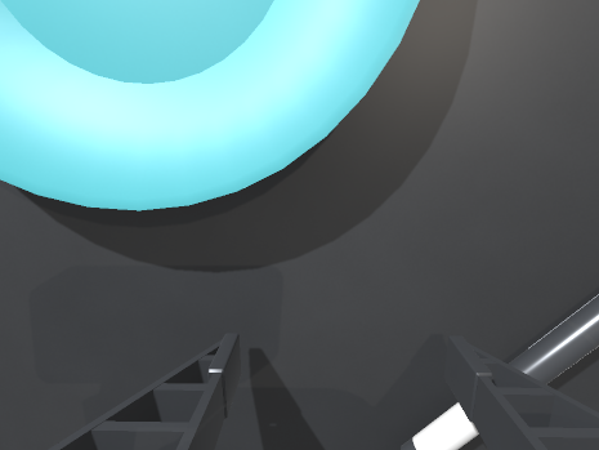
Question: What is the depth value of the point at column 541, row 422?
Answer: 78 mm

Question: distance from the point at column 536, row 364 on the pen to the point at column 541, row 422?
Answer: 28 mm

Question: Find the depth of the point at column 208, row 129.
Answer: 84 mm

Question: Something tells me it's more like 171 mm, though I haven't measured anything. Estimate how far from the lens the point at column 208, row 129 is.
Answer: 84 mm

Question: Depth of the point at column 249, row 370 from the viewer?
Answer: 115 mm

